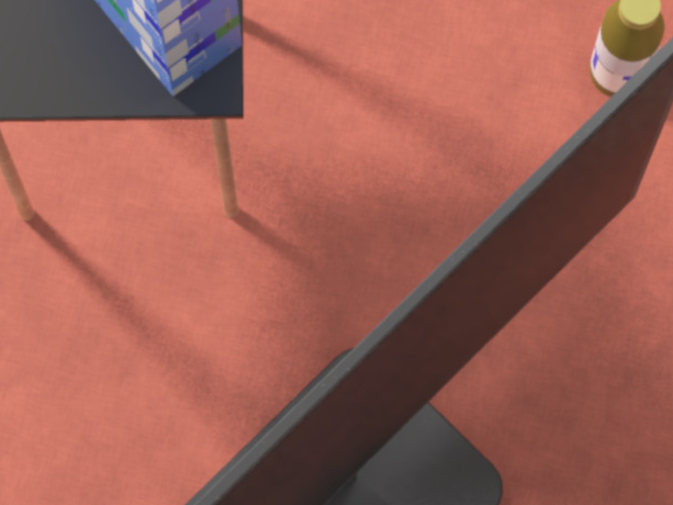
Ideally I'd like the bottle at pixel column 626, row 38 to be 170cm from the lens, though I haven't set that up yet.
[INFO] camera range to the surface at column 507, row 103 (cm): 208
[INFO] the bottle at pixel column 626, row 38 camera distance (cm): 197
